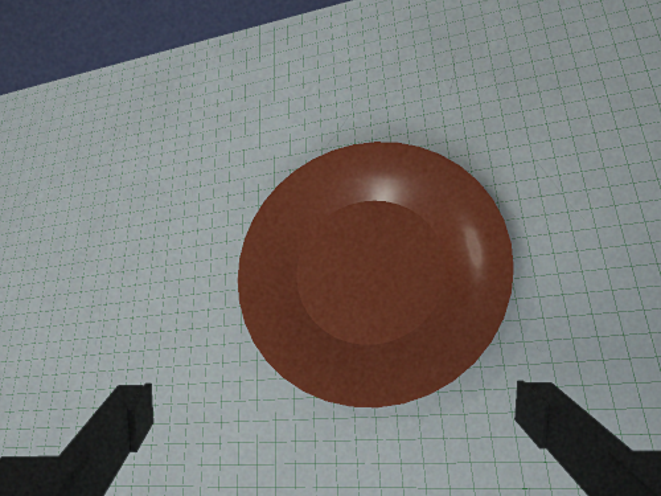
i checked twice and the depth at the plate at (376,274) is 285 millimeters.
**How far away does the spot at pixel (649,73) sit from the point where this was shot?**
approx. 289 millimeters

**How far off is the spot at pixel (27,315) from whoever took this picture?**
approx. 344 millimeters

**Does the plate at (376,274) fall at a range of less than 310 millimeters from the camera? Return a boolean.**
true

